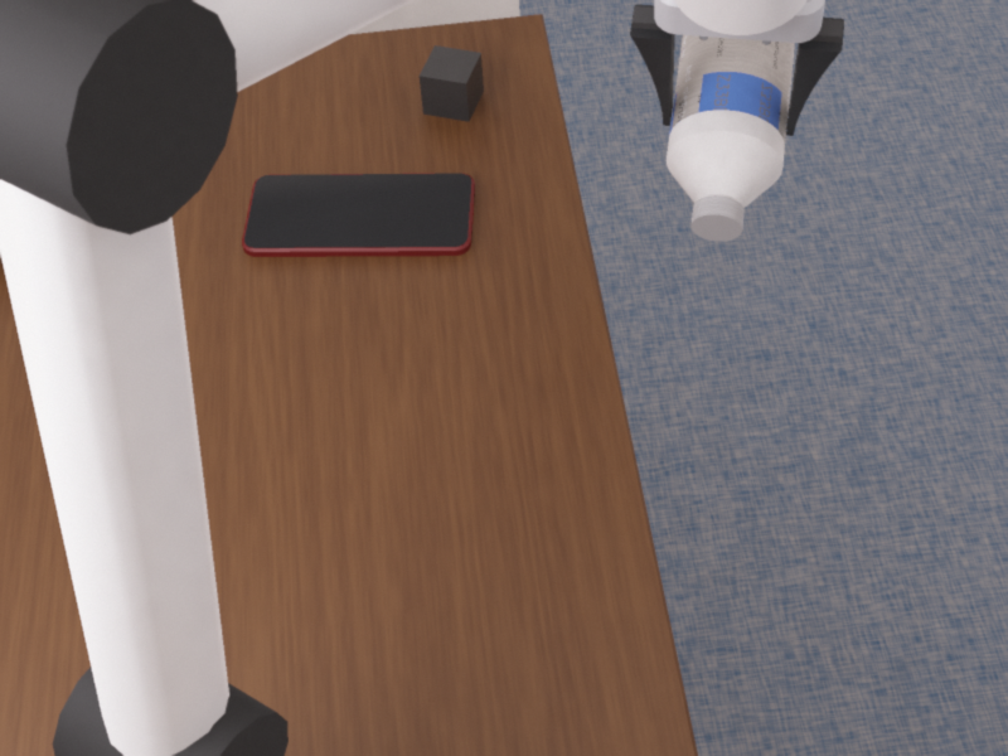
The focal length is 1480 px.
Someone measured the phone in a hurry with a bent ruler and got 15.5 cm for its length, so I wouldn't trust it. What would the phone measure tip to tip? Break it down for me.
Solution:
Distance from the camera ≈ 100.0 cm
Edges: (247, 216), (472, 214)
Size in the image = √((472 - 247)² + (216 - 214)²) = 225 px
Physical size = distance from the camera · size in the image / focal length = 100.0 · 225 / 1480 = 15.2 cm
